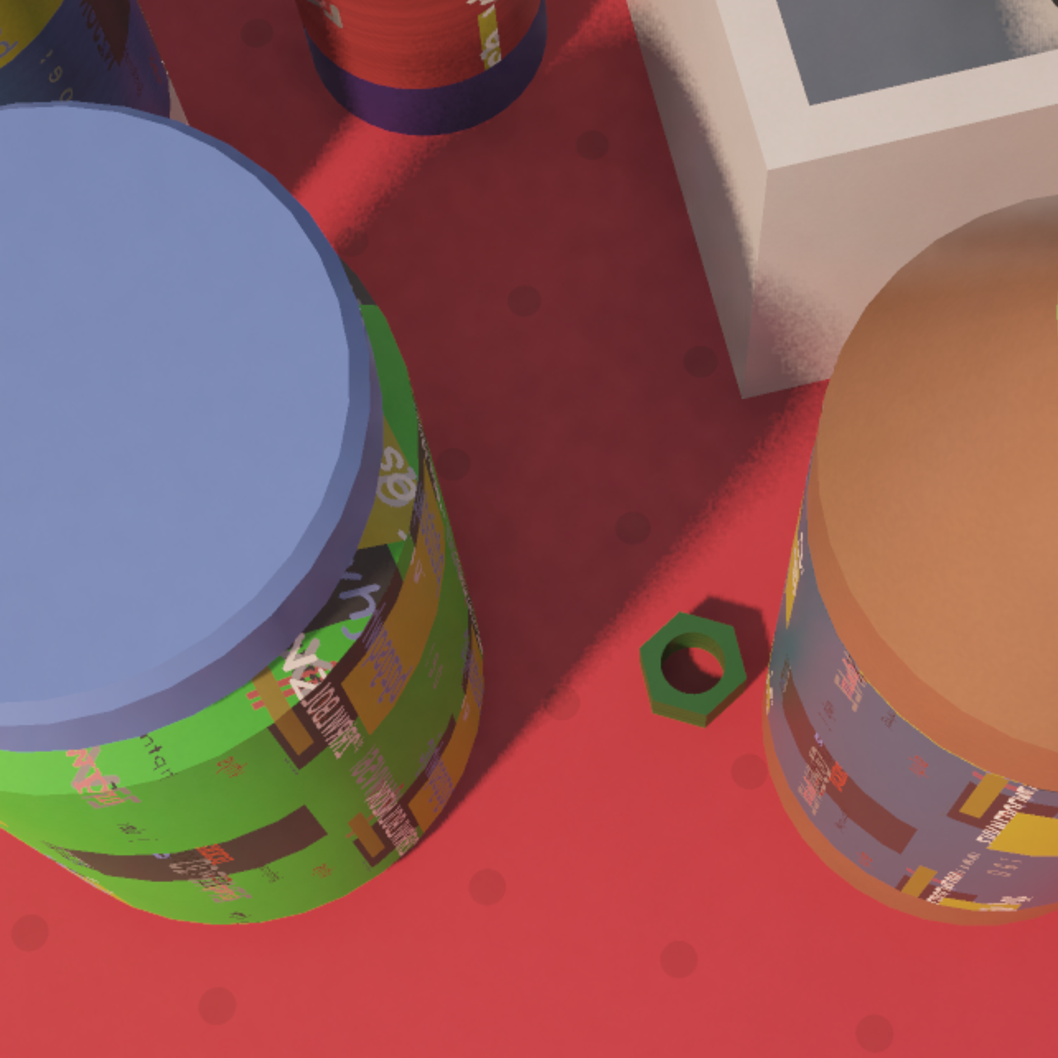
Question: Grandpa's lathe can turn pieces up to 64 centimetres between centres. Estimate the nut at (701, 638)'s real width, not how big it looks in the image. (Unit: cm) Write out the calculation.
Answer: Distance ≈ 31.6 cm
Opposite edges: (644, 681), (740, 657)
Size in the image = √((740 - 644)² + (681 - 657)²) = 99 px
Focal length ≈ 1910 px
Actual size = distance × size in the image / focal length = 31.6 × 99 / 1910 = 1.6 cm
